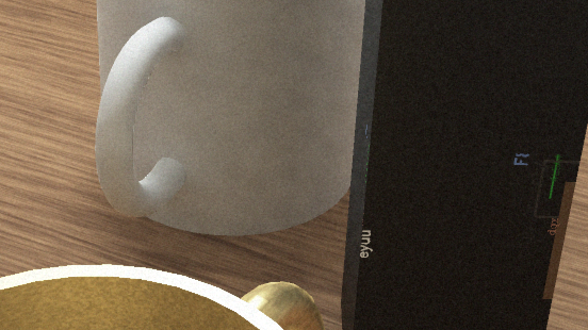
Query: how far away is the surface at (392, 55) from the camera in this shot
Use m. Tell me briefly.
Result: Close to 0.258 m.
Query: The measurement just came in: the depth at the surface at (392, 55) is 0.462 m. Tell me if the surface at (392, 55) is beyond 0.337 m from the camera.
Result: Yes.
